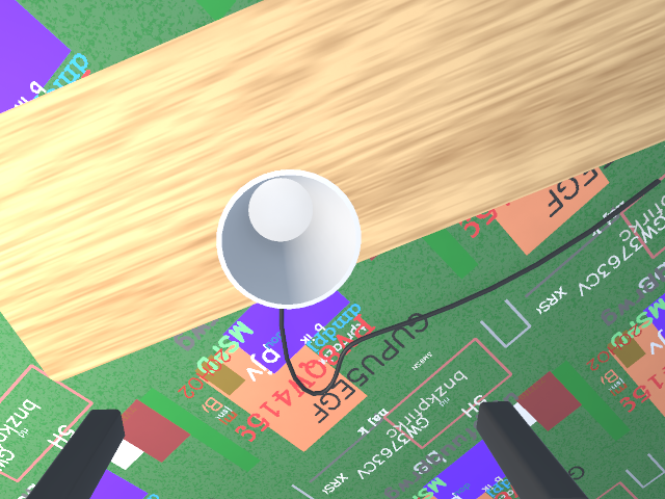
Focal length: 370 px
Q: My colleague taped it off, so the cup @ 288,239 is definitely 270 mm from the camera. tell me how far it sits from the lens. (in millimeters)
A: 270 millimetres
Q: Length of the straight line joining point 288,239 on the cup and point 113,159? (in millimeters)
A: approximately 129 millimetres
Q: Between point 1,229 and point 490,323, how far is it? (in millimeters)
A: approximately 378 millimetres
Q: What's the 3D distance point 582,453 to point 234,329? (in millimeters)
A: approximately 366 millimetres
